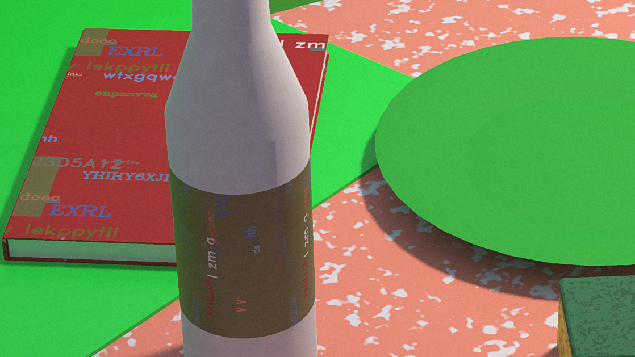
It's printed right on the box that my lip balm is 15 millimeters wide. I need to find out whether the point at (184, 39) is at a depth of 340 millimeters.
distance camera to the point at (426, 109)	1092 millimeters
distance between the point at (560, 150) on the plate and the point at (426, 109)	74 millimeters
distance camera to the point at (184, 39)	1157 millimeters
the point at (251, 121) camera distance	838 millimeters
